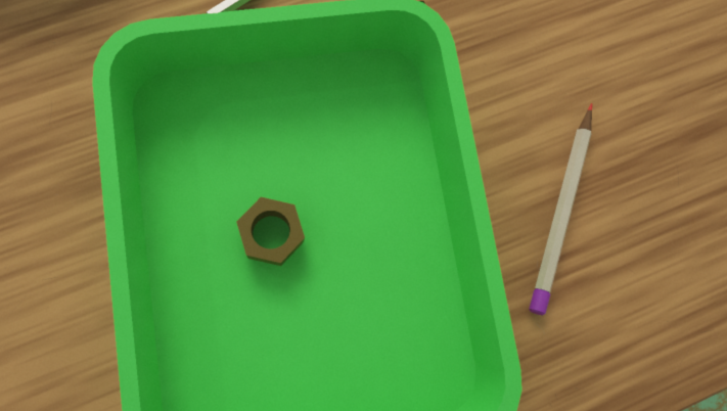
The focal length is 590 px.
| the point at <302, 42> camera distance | 32.9 centimetres |
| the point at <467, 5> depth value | 37.1 centimetres |
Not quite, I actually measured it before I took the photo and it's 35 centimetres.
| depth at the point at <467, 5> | 35 centimetres |
